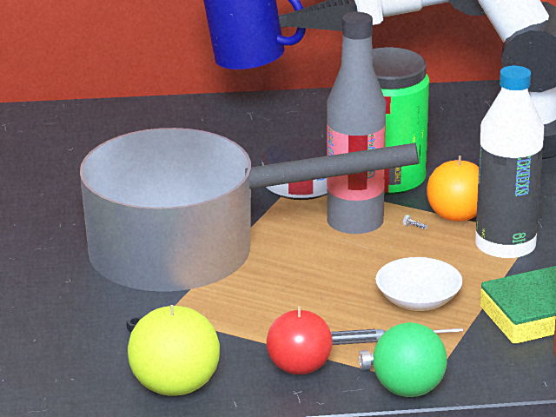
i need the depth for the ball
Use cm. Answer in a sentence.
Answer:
The depth is 159 cm.
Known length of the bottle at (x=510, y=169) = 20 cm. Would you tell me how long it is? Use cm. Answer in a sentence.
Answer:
It's 20 cm.
